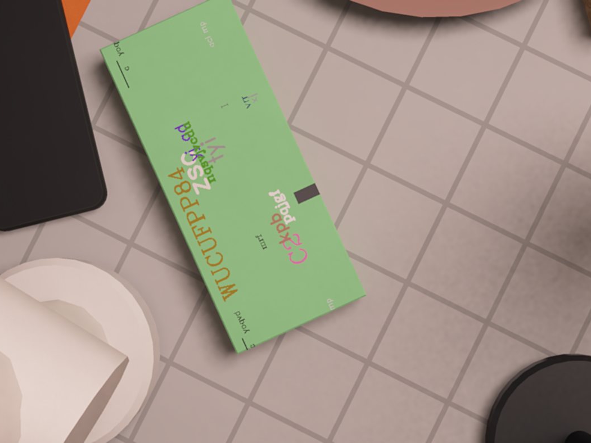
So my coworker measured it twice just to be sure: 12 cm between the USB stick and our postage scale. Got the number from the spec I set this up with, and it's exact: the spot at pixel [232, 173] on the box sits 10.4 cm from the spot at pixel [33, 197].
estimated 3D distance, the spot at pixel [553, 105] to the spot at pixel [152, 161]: 20.8 cm
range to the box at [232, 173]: 48.3 cm
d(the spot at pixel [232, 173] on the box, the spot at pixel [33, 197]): 10.4 cm
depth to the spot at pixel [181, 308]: 50.1 cm
